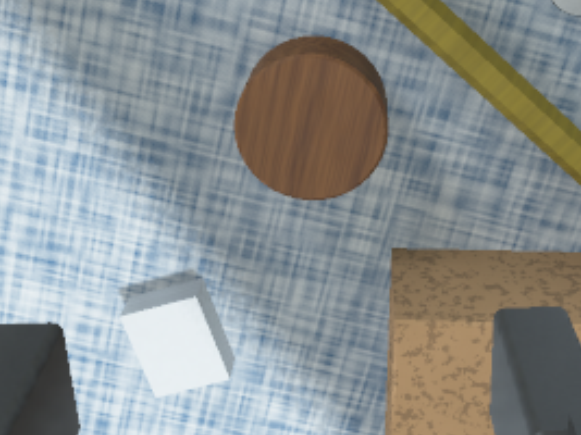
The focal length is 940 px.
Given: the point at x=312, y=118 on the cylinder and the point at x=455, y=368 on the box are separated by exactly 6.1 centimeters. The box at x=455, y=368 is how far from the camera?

19.8 centimeters.

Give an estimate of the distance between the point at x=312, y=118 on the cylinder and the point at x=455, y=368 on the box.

From what you told me, 6.1 centimeters.

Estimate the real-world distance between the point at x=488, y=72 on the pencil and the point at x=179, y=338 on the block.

Straight line: 9.7 centimeters.

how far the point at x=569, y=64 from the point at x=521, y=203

Straight line: 3.5 centimeters.

